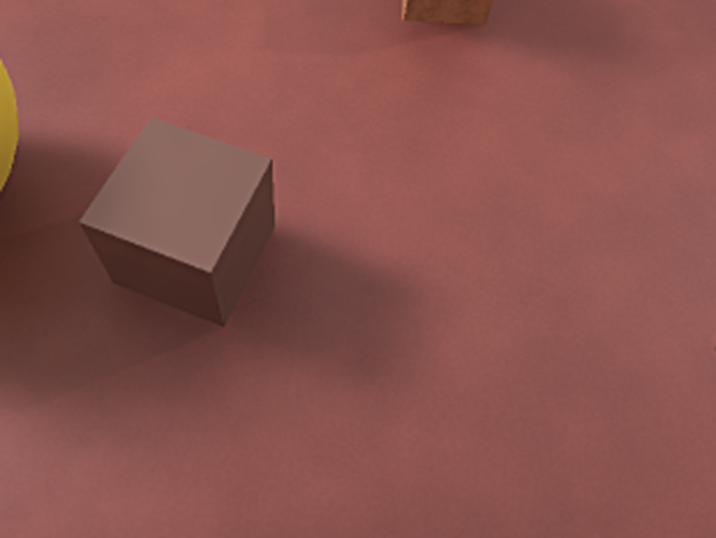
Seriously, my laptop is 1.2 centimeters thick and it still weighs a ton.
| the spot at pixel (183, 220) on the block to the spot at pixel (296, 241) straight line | 4 centimeters |
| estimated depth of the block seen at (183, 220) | 13.8 centimeters |
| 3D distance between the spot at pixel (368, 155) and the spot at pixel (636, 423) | 9.4 centimeters |
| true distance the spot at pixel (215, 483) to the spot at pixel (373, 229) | 7.3 centimeters |
